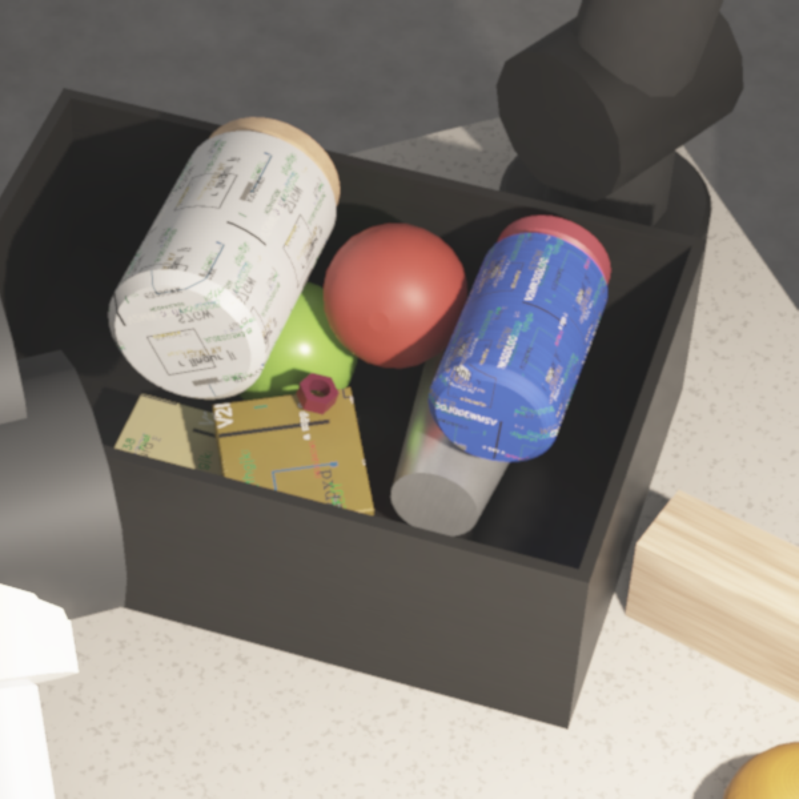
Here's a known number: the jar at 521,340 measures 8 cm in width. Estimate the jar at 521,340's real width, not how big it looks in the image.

The physical width of the jar at 521,340 comes out to 8 cm.

